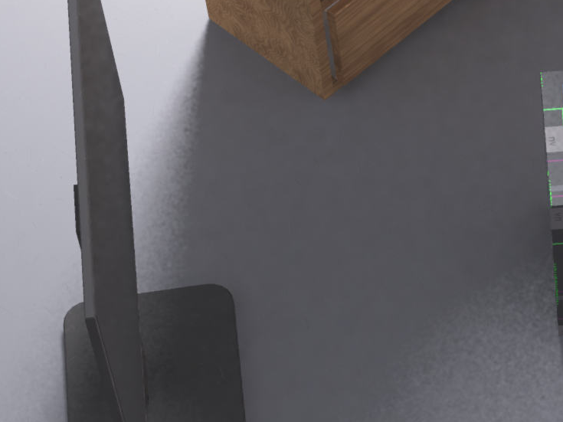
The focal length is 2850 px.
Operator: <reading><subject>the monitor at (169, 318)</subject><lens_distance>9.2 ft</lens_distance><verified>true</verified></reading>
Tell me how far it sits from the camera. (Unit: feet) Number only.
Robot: 9.2
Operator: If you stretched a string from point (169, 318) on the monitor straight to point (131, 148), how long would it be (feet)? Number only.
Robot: 0.8
